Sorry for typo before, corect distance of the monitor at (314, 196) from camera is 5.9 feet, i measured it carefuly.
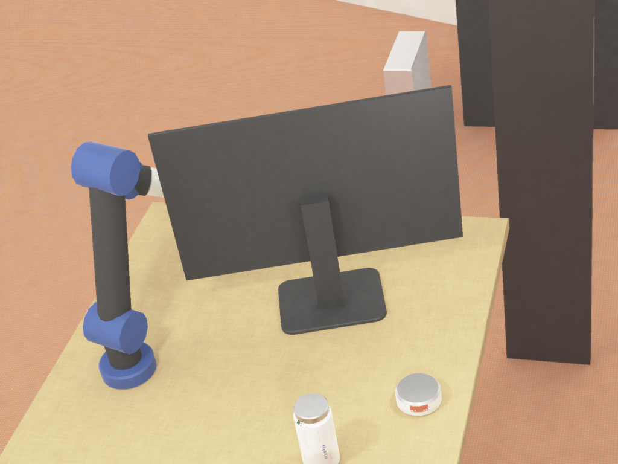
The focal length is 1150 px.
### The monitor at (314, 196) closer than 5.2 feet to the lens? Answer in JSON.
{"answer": false}

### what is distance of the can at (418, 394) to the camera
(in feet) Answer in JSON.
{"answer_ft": 5.6}

